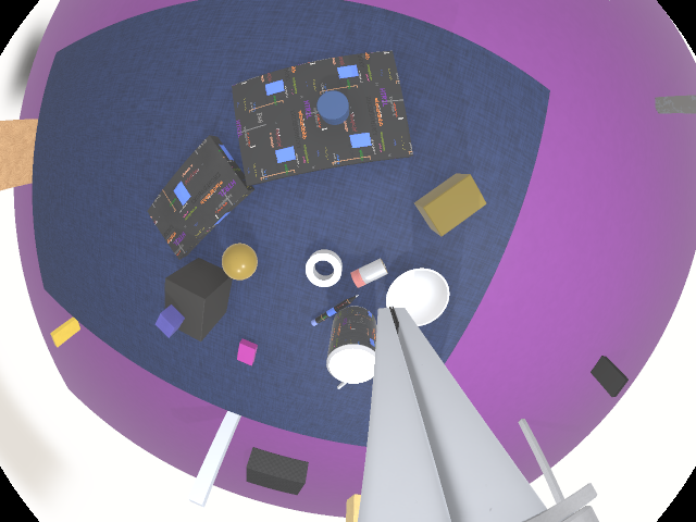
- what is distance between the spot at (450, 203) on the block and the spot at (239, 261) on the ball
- 298 millimeters or so.
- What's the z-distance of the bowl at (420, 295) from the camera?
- 396 millimeters.
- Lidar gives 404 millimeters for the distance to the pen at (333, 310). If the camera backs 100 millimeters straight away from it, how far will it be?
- Going by the figure you gave, it's 504 millimeters.
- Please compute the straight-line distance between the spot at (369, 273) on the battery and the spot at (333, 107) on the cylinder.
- It comes to 232 millimeters.
